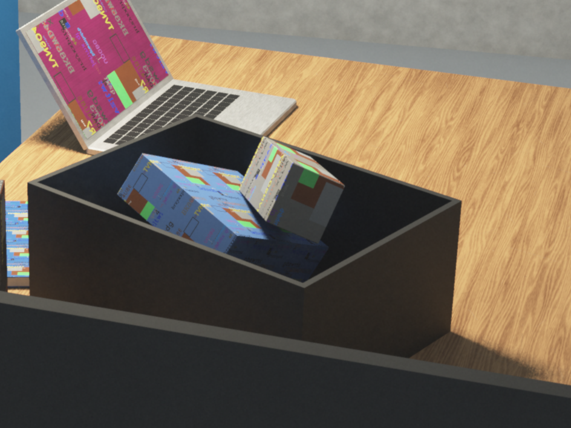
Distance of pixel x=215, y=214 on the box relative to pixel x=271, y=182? approximately 0.07 metres
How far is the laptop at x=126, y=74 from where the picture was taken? approximately 2.72 metres
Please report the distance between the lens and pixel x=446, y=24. approximately 5.5 metres
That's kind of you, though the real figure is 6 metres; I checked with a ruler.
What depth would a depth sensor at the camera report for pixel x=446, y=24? 6 metres
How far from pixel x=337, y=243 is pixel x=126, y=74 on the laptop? approximately 0.74 metres
